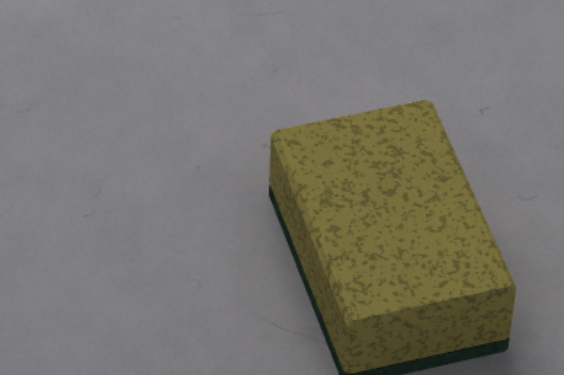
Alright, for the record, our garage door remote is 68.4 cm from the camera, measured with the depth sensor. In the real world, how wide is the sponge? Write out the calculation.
Distance ≈ 101.3 cm
Edge pixels: (300, 276), (479, 206)
Size in pixels = √((479 - 300)² + (276 - 206)²) = 192 px
Focal length ≈ 2900 px
Actual size = distance × size in pixels / focal length = 101.3 × 192 / 2900 = 6.7 cm
